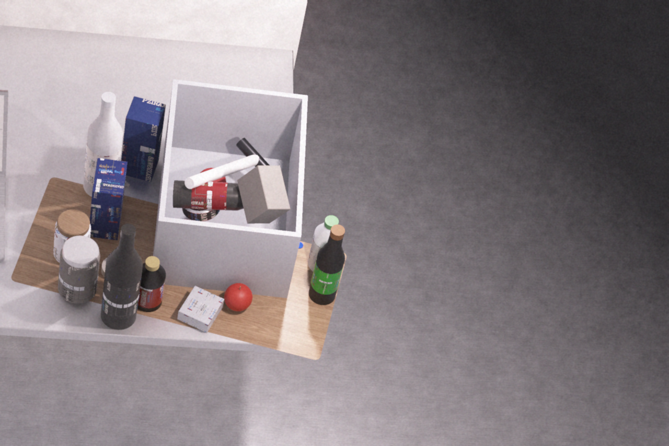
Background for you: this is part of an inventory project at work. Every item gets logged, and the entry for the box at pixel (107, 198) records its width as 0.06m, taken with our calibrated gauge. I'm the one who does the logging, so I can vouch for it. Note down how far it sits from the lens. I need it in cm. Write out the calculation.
Actual size = 6.0 cm, as given
Endpoints: (92, 197), (122, 201)
Apparent size = √((122 - 92)² + (201 - 197)²) = 30 px
Focal length ≈ 2000 px
Depth = focal length · actual size / apparent size = 2000 · 6.0 / 30 = 400.0 cm
